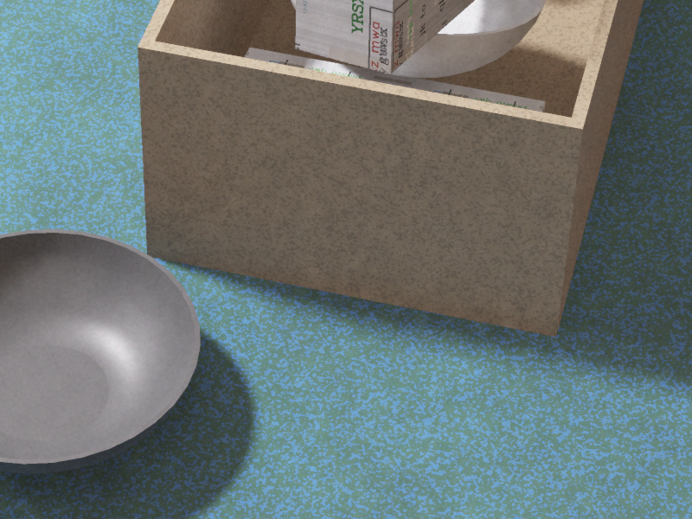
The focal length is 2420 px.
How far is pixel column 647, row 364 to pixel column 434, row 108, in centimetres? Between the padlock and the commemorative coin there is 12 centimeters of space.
22 centimeters
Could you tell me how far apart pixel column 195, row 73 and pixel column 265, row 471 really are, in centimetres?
23 centimeters
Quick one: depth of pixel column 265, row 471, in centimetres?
139 centimeters
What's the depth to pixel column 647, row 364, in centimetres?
146 centimeters
